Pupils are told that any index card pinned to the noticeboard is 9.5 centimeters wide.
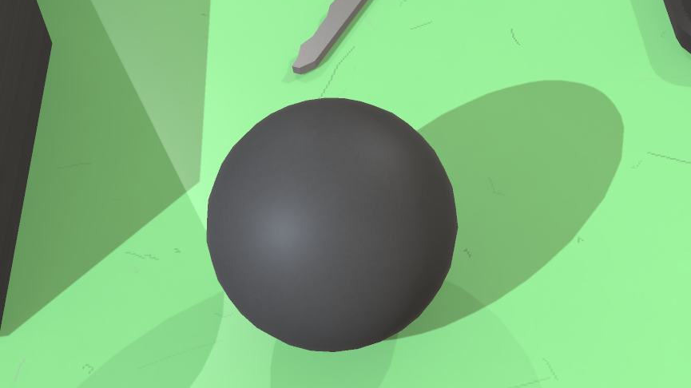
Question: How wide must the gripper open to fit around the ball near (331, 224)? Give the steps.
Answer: Distance ≈ 25.7 cm
Edge pixels: (207, 219), (457, 230)
Size in pixels = √((457 - 207)² + (230 - 219)²) = 250 px
Focal length ≈ 1550 px
Actual size = distance · size in pixels / focal length = 25.7 · 250 / 1550 = 4.1 cm
